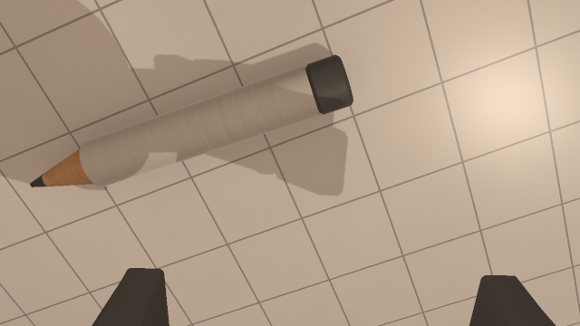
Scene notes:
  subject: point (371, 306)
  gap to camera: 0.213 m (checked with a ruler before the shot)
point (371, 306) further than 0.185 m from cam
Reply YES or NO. YES
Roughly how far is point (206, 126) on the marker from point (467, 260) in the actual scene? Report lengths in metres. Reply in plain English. From point (206, 126) on the marker to point (467, 260) it is 0.137 m.
